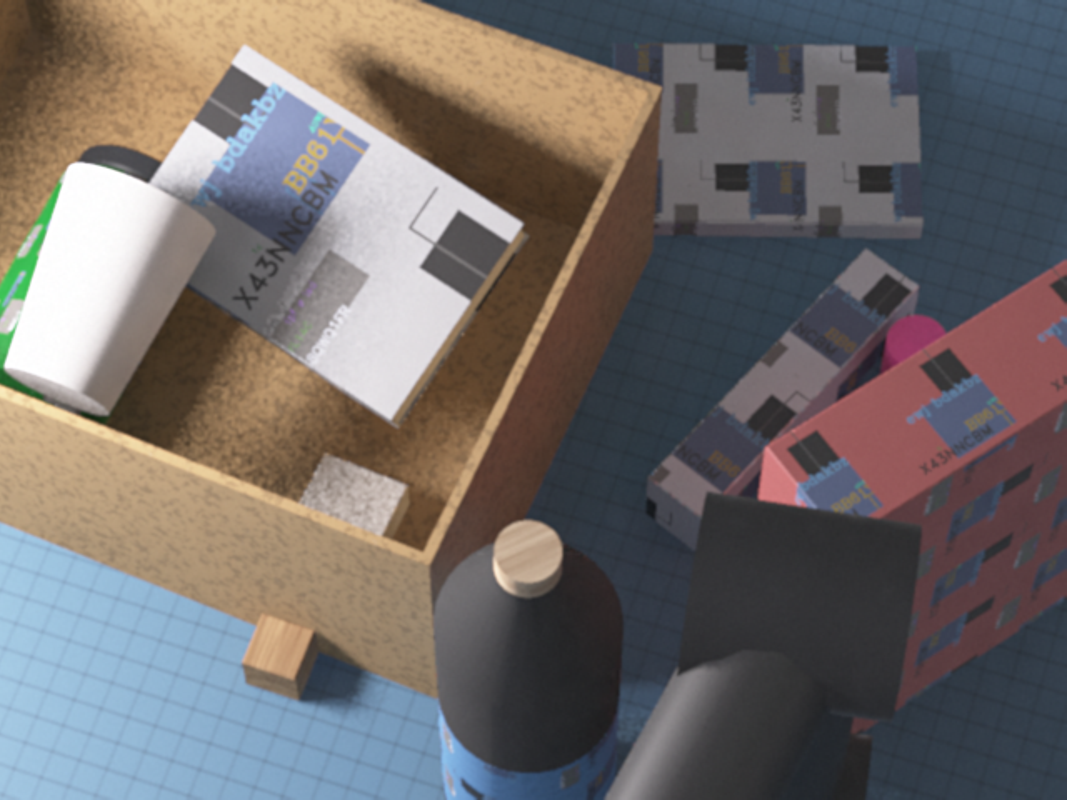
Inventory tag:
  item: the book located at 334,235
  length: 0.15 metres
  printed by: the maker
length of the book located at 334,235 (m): 0.15
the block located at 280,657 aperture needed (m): 0.03
